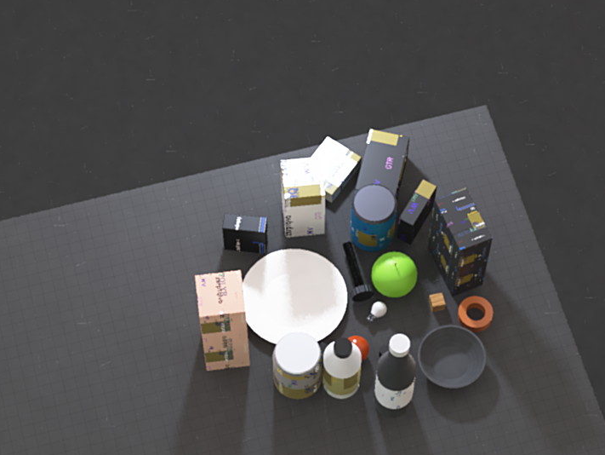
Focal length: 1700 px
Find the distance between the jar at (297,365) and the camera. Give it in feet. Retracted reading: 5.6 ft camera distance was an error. It's about 8.7 ft away.
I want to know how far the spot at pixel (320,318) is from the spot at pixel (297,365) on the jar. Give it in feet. Straight line: 0.5 ft.
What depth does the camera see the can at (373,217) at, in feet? About 9 ft.
